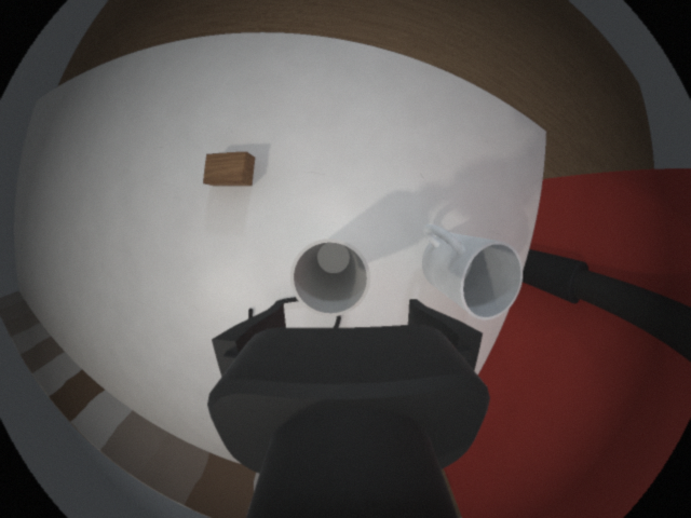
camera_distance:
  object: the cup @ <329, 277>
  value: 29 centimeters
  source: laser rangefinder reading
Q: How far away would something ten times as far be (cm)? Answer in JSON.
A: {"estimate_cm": 290}
